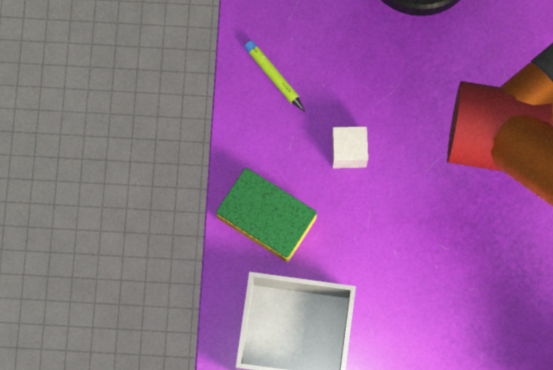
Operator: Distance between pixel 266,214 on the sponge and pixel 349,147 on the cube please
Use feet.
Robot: 0.4 feet
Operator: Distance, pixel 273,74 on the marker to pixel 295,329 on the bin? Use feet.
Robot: 1 foot
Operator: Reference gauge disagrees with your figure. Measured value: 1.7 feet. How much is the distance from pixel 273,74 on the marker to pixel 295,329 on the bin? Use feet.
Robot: 1.7 feet
